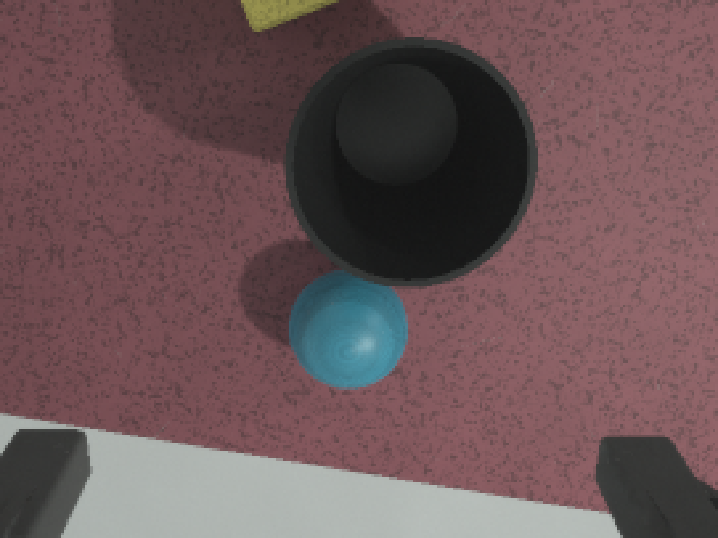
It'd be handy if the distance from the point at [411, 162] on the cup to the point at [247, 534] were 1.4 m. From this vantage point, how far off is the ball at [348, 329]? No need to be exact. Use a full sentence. Relative to the camera, the ball at [348, 329] sits at a depth of 0.38 m.
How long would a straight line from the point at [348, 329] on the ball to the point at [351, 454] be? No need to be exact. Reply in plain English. Straight-line distance, the point at [348, 329] on the ball to the point at [351, 454]: 0.11 m.
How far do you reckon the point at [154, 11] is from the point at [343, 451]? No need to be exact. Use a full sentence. Going straight from the point at [154, 11] to the point at [343, 451] covers 0.24 m.
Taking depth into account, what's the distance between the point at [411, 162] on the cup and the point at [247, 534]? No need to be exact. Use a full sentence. In the real scene, the point at [411, 162] on the cup and the point at [247, 534] are separated by 1.1 m, point to point.
